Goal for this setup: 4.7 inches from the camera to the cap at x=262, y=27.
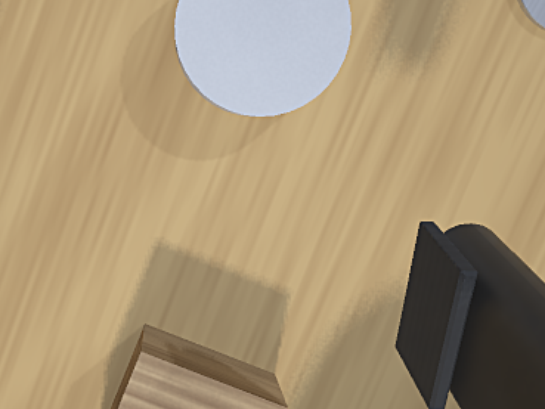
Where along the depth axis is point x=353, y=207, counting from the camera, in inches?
6.6 inches
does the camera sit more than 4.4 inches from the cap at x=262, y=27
yes
